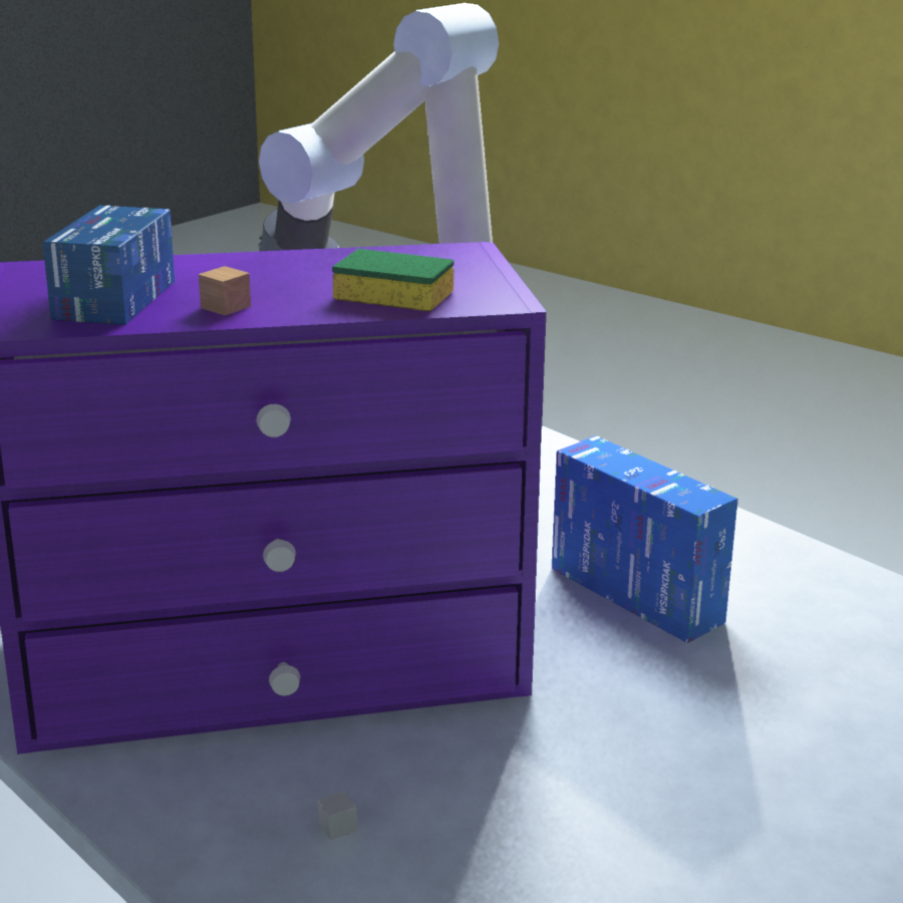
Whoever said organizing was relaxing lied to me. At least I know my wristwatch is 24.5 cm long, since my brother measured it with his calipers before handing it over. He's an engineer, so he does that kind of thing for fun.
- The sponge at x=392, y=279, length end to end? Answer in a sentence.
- It's about 10.3 cm long.
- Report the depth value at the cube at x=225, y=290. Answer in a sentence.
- Its depth is about 118.3 cm.
